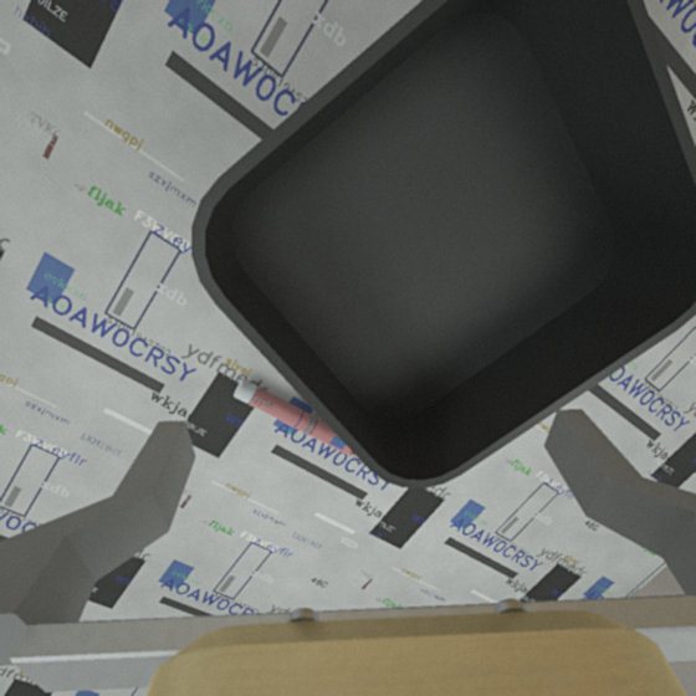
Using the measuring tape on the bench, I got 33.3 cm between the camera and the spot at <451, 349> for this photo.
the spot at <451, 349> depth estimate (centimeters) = 33.3
